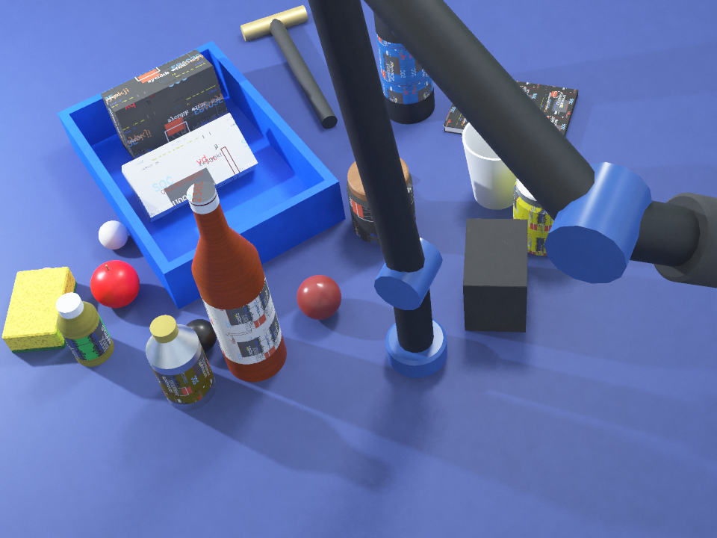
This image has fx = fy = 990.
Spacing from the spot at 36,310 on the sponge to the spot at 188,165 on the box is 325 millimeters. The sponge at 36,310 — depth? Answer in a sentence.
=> The distance between the lens and the sponge at 36,310 is 1447 millimeters.
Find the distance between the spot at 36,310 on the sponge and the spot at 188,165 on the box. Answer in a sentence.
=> From the spot at 36,310 on the sponge to the spot at 188,165 on the box it is 325 millimeters.
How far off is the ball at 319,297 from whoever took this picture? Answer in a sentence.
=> The ball at 319,297 is at a depth of 1385 millimeters.
